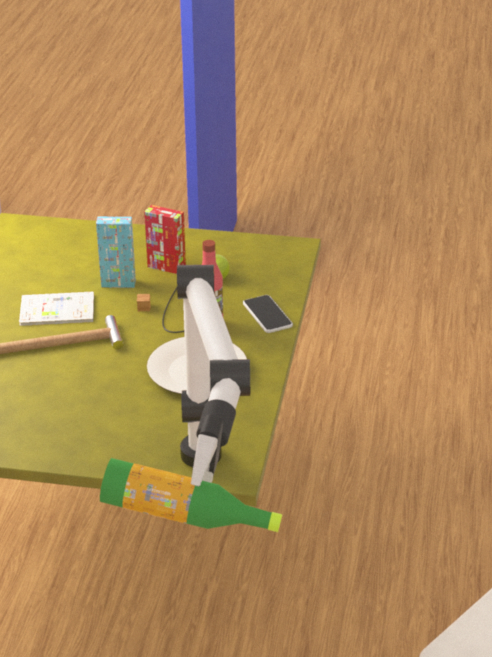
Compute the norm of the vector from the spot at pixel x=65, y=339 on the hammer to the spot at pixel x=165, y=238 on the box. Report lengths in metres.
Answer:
About 0.41 m.
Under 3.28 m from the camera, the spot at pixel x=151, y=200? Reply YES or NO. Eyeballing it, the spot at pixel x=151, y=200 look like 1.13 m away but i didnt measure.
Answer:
NO.
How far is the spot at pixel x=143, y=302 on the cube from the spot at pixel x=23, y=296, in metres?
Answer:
About 0.31 m.
